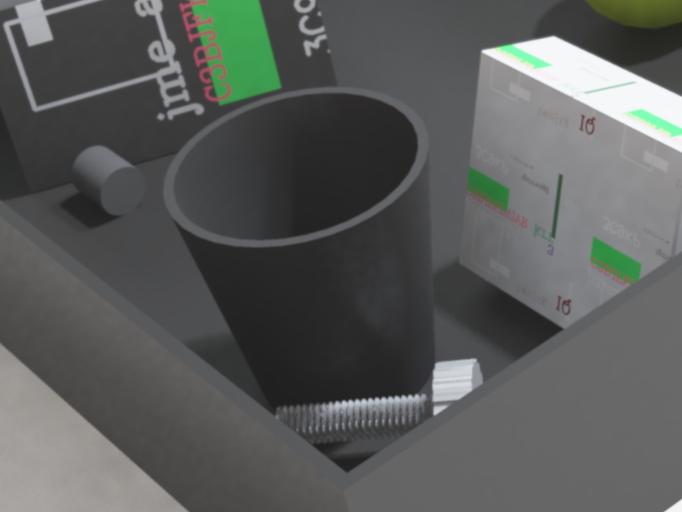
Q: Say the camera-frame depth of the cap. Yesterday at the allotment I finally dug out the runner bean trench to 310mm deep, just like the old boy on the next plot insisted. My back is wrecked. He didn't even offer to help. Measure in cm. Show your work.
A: Real span: about 1.8 cm
Edges: (93, 201), (123, 160)
Span in the image = sqrt((123 - 93)^2 + (201 - 160)^2) = 51 px
Focal length: about 2100 px
Distance = focal length * real span / span in the image = 2100 * 1.8 / 51 = 74.1 cm
